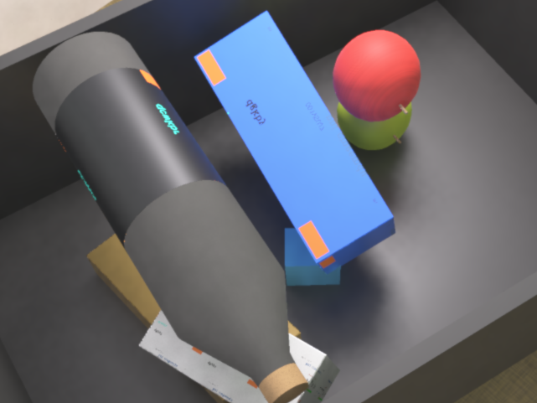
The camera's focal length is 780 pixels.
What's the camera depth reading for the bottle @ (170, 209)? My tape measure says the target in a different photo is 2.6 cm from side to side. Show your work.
Actual size ≈ 8.5 cm
Opposite edges: (126, 252), (229, 190)
Size in the image = √((229 − 126)² + (252 − 190)²) = 120 px
Distance from the camera = focal length × actual size ÷ size in the image = 780 × 8.5 ÷ 120 = 55.2 cm
